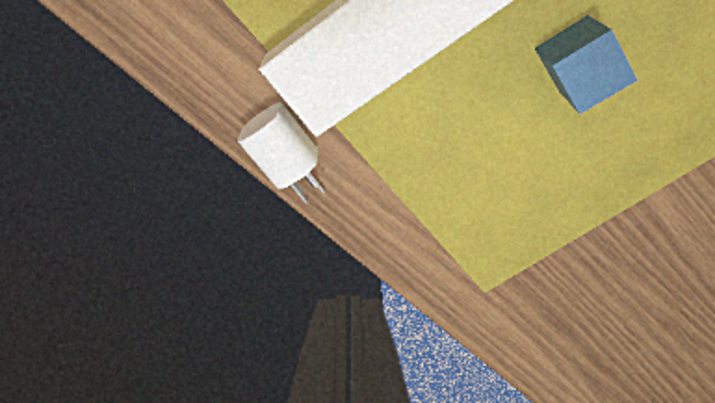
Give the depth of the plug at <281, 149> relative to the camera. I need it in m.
0.317 metres
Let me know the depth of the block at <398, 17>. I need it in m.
0.281 metres
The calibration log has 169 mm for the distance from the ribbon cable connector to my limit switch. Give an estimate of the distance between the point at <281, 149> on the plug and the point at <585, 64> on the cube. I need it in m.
0.167 metres
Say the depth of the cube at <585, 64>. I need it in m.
0.293 metres
